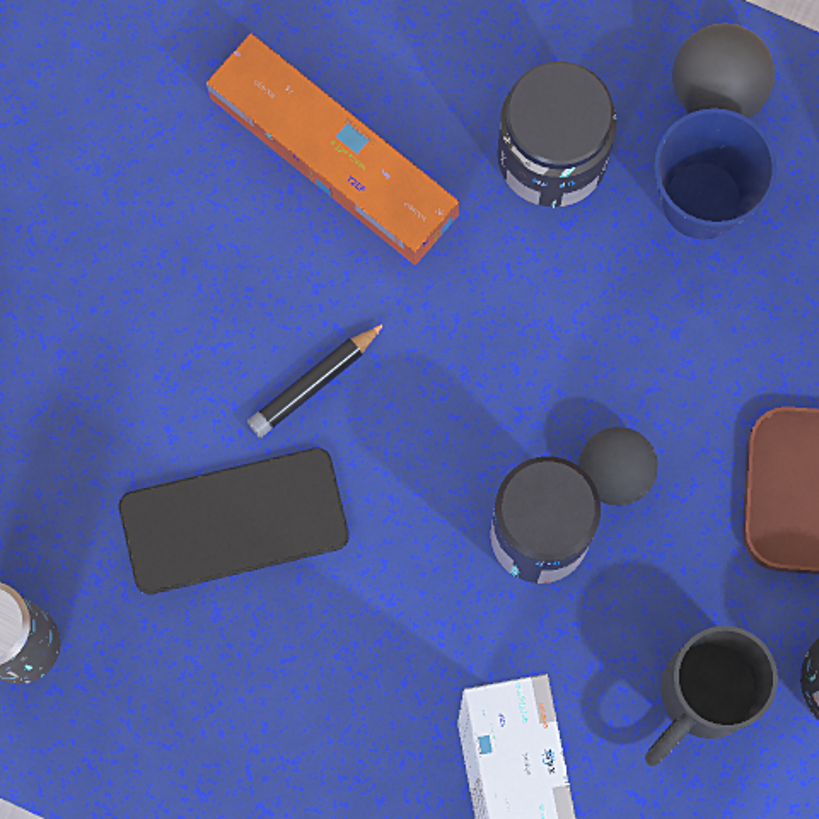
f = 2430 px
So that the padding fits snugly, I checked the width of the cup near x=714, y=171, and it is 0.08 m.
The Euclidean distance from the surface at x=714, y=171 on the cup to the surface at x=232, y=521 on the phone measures 0.41 m.
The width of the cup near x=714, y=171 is 0.08 m.
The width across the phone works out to 0.07 m.
